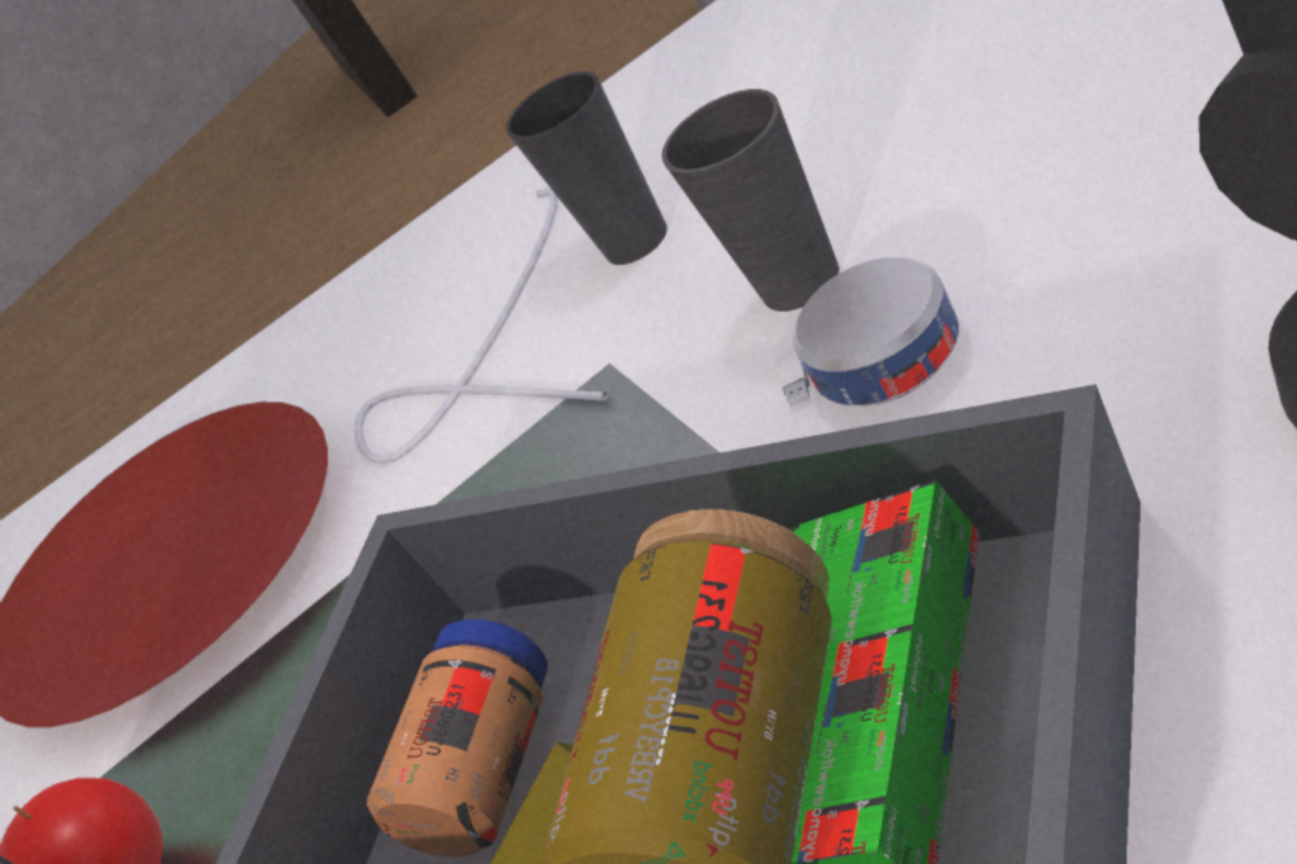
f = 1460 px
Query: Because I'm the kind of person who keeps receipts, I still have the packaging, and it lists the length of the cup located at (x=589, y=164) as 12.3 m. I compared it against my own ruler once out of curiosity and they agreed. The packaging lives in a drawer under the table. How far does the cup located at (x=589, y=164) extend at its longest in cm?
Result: Roughly 12.3 centimeters. The 12.3 m figure must have the wrong number or unit.
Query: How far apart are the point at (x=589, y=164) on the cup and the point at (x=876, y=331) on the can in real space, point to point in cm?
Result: Around 26.4 centimeters, point to point.
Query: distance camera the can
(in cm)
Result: 74.8 centimeters from the camera.
